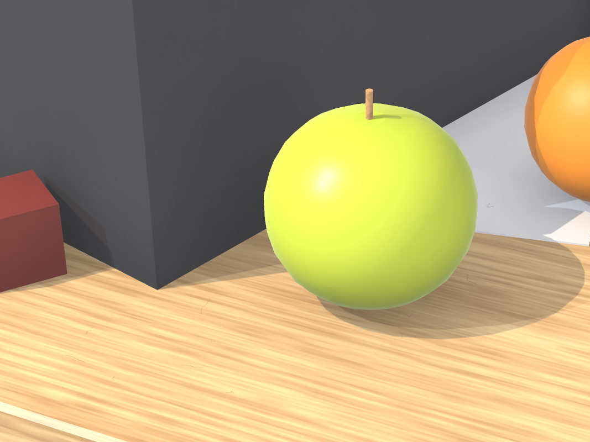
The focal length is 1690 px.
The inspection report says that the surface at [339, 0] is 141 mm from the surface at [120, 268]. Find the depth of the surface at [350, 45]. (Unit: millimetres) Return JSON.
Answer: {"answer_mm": 707}
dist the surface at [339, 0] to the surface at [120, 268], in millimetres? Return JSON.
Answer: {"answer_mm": 141}
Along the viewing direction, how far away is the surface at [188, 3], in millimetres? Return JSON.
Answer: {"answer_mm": 627}
